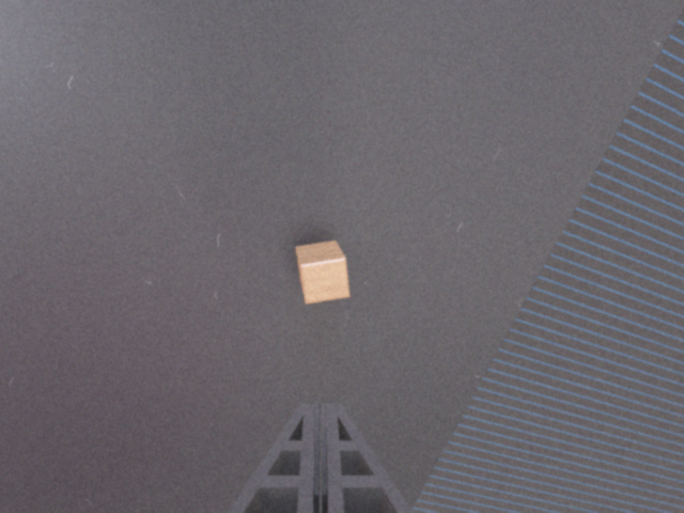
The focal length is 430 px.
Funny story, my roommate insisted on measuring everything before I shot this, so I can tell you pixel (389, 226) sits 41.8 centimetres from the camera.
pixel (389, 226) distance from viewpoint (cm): 41.8
